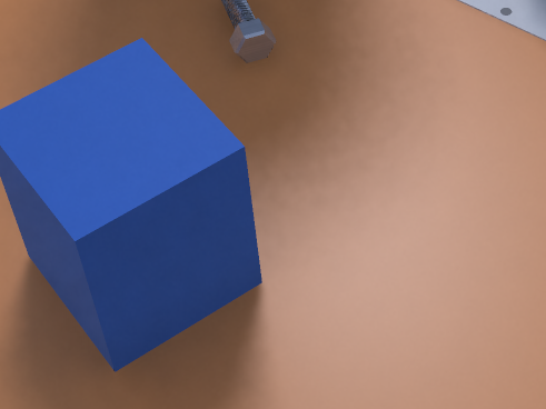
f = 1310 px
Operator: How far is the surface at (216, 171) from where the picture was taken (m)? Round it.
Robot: 0.25 meters
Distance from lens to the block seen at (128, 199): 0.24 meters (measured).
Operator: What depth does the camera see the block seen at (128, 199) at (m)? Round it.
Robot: 0.24 meters
